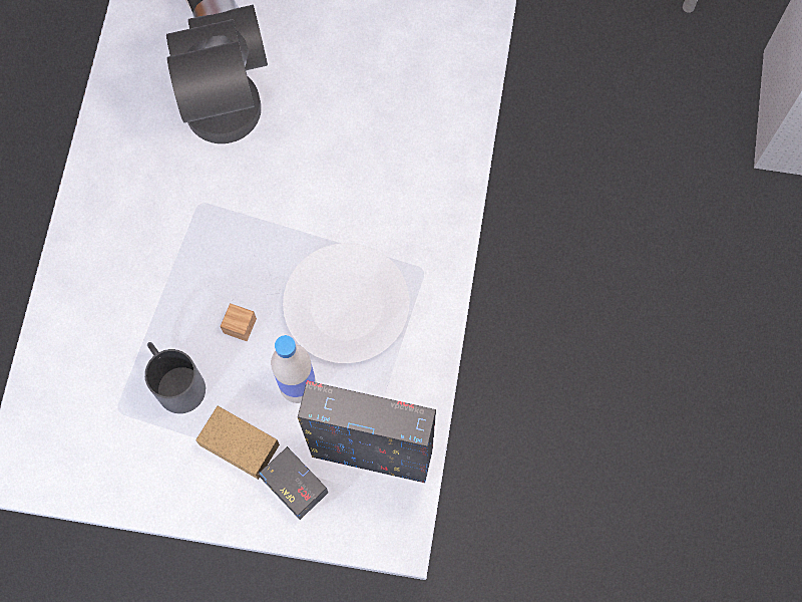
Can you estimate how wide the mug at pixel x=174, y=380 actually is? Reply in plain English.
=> The mug at pixel x=174, y=380 has a width of 0.09 m.
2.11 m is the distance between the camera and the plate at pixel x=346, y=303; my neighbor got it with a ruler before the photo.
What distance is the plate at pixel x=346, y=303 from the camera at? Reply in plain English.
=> The distance between the lens and the plate at pixel x=346, y=303 is 2.11 m.
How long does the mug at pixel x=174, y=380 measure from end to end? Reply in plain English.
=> The longest visible dimension of the mug at pixel x=174, y=380 is 0.13 m.
